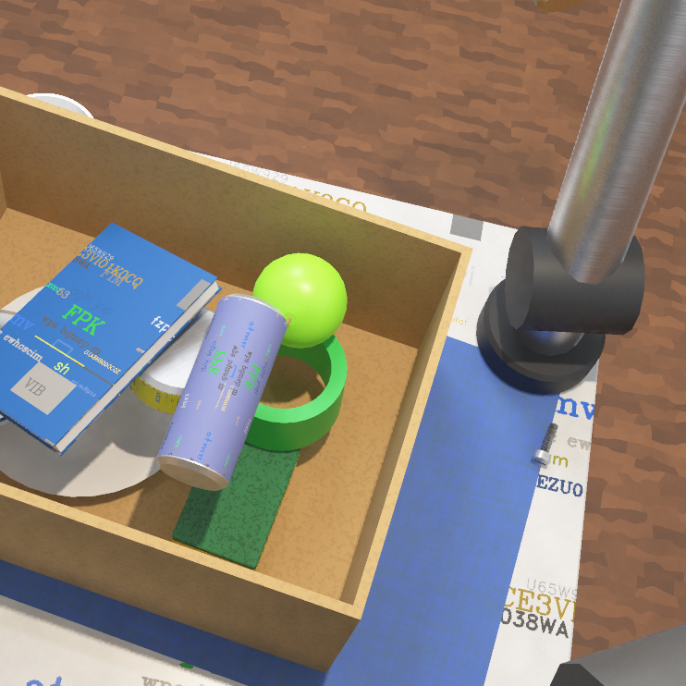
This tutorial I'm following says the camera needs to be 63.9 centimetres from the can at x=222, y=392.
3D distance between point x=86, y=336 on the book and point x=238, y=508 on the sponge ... 17.9 centimetres
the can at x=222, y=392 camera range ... 83.5 centimetres
